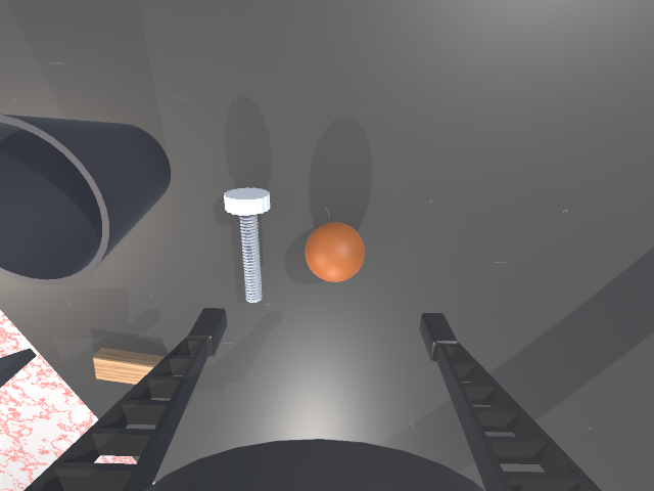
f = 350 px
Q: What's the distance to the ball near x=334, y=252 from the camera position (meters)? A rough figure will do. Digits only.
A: 0.21
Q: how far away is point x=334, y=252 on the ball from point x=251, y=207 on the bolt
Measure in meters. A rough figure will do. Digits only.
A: 0.06
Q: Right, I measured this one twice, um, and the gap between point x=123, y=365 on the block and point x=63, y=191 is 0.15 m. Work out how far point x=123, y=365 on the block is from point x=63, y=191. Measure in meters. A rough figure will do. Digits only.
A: 0.15
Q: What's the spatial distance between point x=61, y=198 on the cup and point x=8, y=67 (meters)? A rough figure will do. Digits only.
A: 0.08
